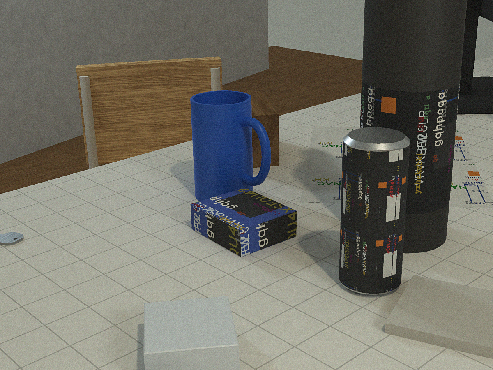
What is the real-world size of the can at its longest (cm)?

14 cm

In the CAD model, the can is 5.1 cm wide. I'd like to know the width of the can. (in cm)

5.1 cm

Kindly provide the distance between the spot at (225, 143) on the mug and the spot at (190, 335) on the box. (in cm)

30.1 cm

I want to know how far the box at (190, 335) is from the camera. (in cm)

49.2 cm

